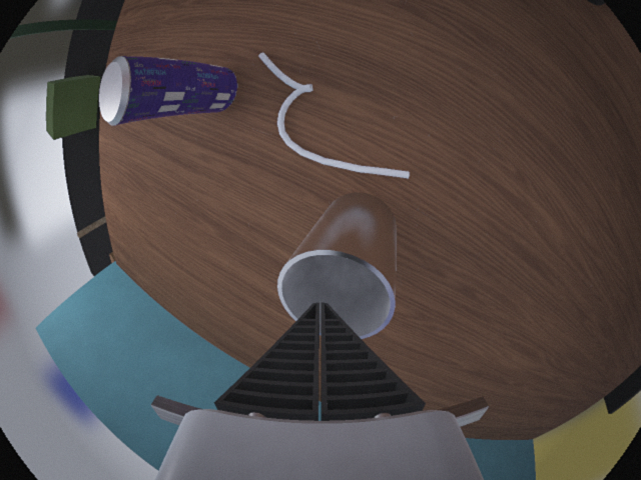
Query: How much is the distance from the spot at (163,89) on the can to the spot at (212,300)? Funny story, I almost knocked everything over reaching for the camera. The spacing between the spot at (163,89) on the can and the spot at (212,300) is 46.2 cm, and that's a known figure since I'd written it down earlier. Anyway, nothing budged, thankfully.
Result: I'll go with the given 46.2 cm.
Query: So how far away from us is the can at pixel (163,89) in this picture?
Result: 14.9 cm from the camera.
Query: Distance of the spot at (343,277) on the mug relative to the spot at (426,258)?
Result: Straight line: 12 cm.
